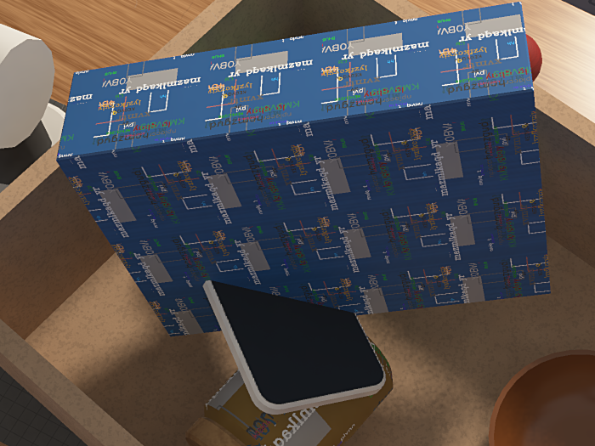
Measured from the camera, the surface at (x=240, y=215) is 51 centimetres away.
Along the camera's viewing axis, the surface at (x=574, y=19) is 76 centimetres out.
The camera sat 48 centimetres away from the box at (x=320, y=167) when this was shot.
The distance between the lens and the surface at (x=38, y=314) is 65.8 centimetres.
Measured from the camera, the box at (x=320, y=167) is 48 centimetres away.
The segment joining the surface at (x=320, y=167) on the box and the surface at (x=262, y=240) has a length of 6.2 centimetres.
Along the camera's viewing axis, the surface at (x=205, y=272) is 54.7 centimetres out.
